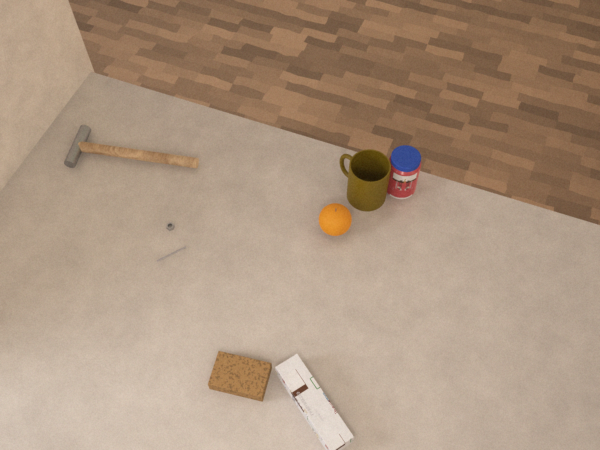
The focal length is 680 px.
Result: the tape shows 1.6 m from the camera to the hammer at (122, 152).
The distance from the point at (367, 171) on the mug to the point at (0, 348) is 0.9 m.
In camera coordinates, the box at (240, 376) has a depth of 1.3 m.
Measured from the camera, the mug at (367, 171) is 1.6 m away.
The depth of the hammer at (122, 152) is 1.6 m.
